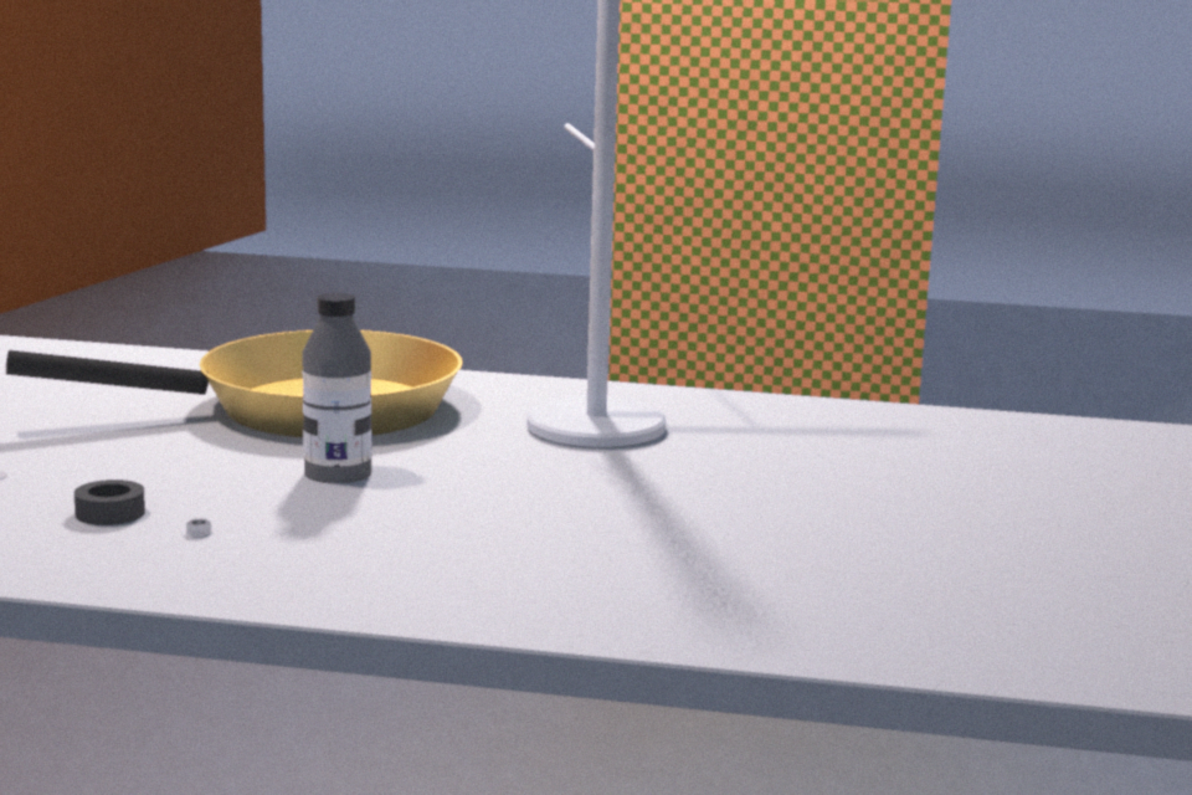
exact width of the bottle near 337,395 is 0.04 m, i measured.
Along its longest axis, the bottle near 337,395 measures 0.12 m.
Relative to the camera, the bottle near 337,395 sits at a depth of 1.08 m.
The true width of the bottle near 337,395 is 0.04 m.
